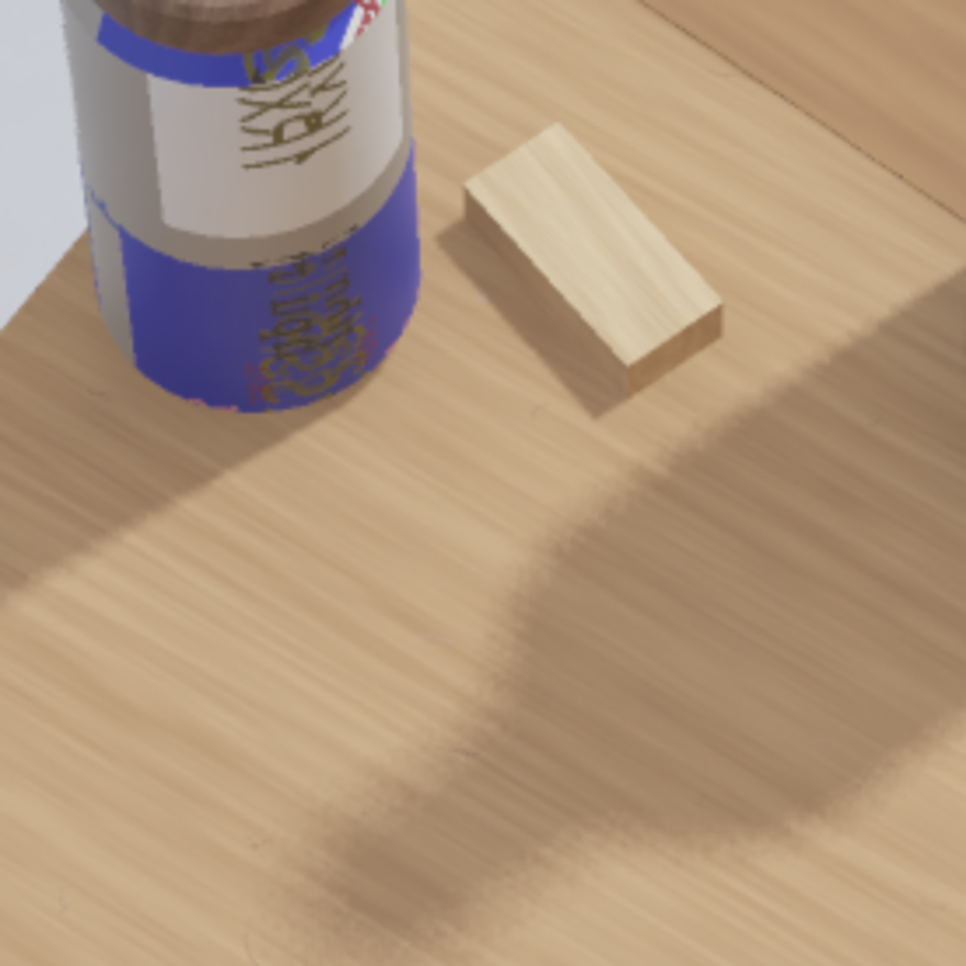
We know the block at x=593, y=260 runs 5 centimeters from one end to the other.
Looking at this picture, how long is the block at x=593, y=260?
5 centimeters
